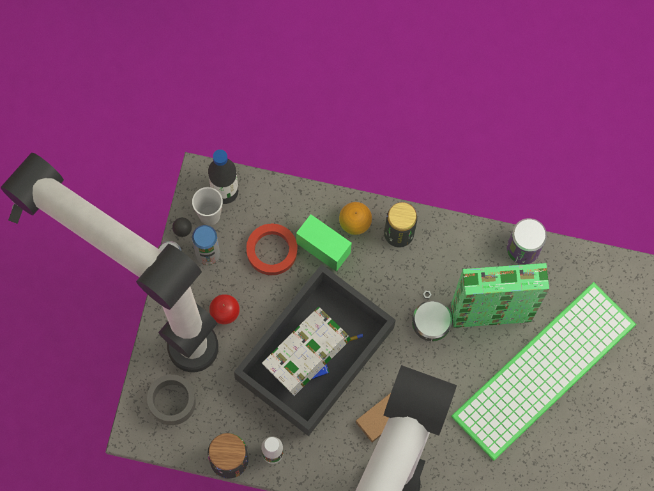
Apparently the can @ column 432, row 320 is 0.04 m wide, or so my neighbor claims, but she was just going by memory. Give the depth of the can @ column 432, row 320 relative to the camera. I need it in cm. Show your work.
Physical size ≈ 8.5 cm
Endpoints: (412, 320), (451, 320)
Apparent size = 451 − 412 = 39 px
Focal length ≈ 1680 px
Depth = focal length × physical size / apparent size = 1680 × 8.5 / 39 = 366.2 cm
